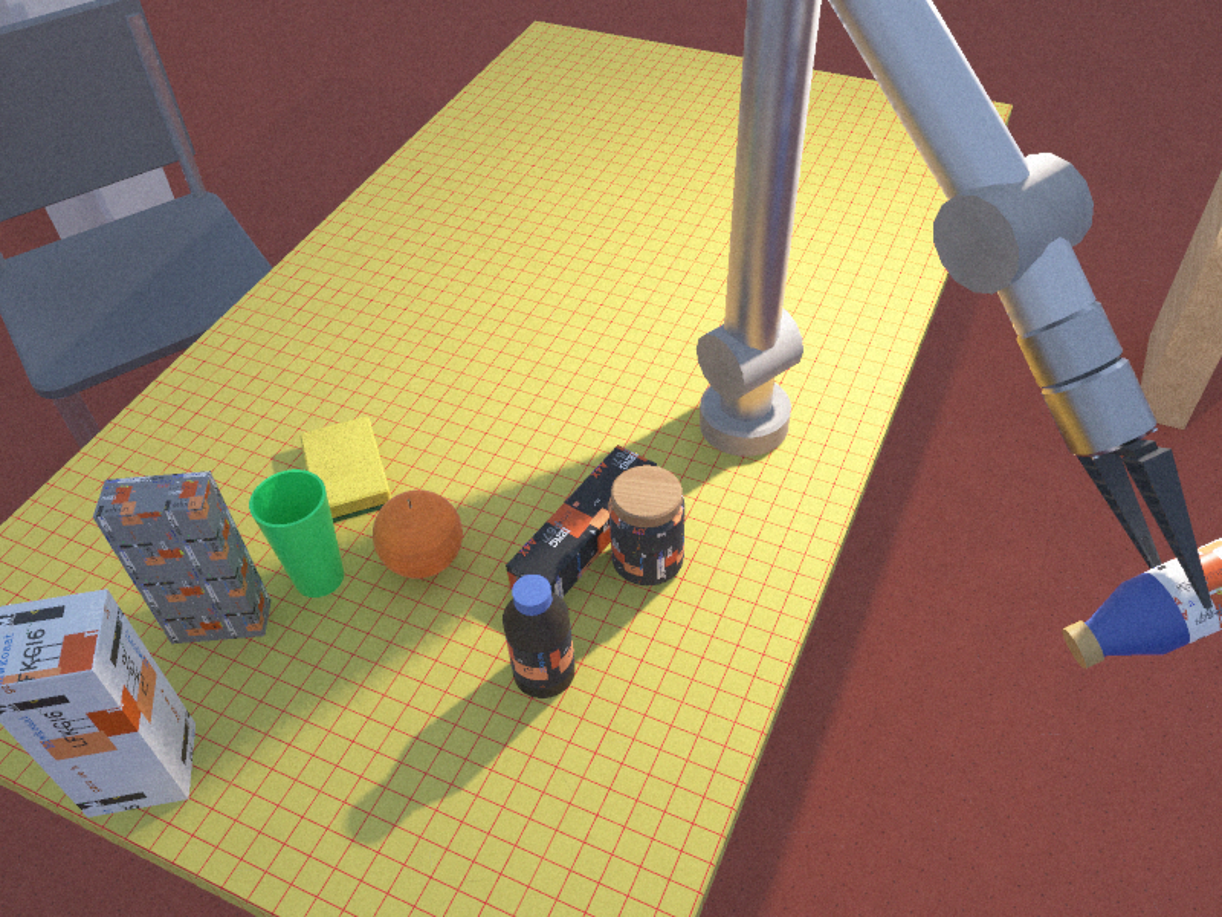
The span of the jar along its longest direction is 0.108 meters.
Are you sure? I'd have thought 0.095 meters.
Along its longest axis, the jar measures 0.108 meters.
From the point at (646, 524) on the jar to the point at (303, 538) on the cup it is 0.293 meters.
